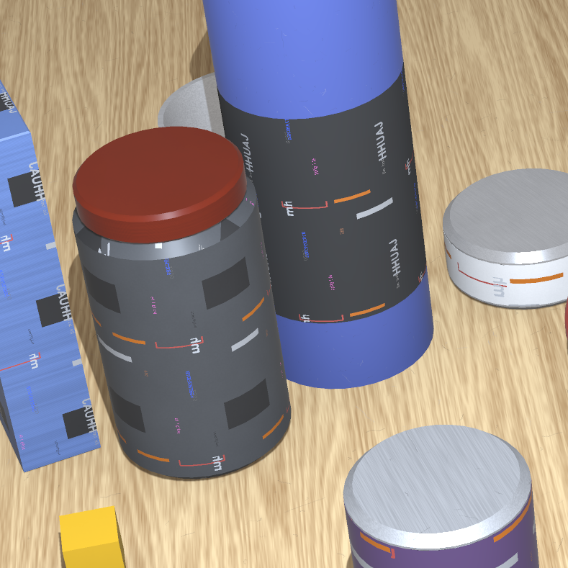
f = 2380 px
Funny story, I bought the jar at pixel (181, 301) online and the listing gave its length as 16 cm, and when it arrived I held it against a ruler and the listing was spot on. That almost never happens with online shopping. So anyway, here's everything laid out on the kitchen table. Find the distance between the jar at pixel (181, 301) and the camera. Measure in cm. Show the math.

True span = 16.0 cm (as stated)
Endpoints: (148, 129), (217, 475)
Apparent span = sqrt((217 - 148)^2 + (475 - 129)^2) = 353 px
Depth = focal length * true span / apparent span = 2380 * 16.0 / 353 = 107.9 cm
